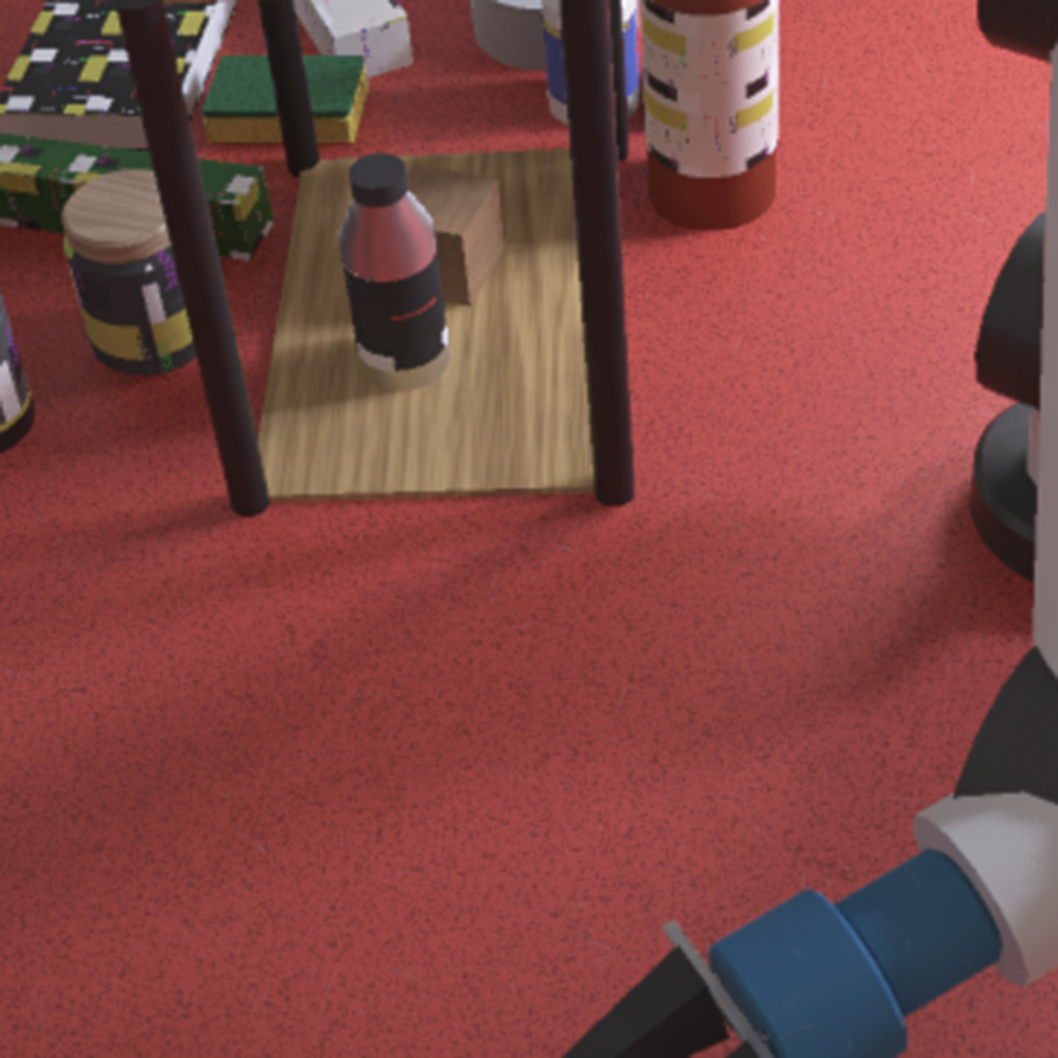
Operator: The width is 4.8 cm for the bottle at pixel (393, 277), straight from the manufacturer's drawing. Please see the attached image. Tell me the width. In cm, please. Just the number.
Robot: 4.8
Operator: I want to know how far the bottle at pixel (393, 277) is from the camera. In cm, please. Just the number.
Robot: 116.7
